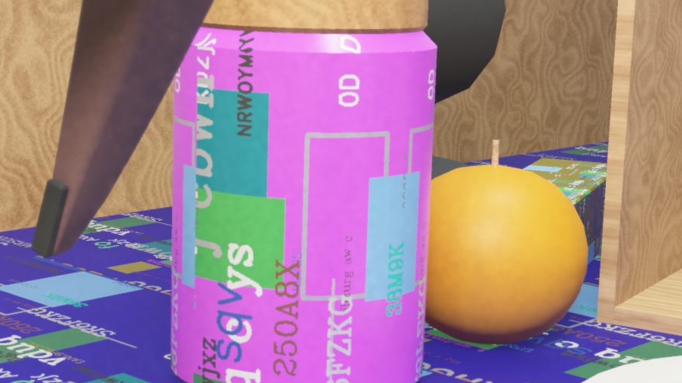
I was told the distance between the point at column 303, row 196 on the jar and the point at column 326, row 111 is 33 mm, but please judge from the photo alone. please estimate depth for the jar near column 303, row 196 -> Maybe 426 mm.
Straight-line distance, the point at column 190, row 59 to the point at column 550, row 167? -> Just about 332 mm.
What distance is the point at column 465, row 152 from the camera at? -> I'd say 1208 mm.
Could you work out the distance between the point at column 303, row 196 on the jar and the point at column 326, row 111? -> They're about 27 mm apart.
